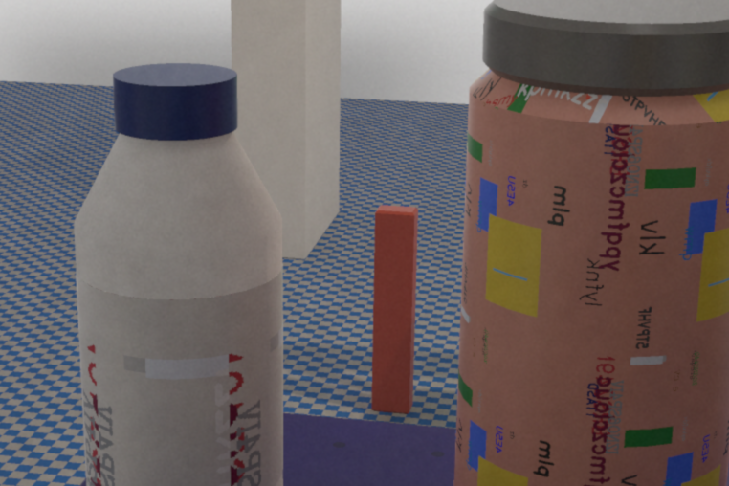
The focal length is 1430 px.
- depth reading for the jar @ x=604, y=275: 30.3 centimeters.
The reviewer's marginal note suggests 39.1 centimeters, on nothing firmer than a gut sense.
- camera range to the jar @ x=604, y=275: 30.3 centimeters.
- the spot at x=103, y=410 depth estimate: 35.2 centimeters.
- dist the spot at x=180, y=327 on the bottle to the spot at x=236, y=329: 1.4 centimeters.
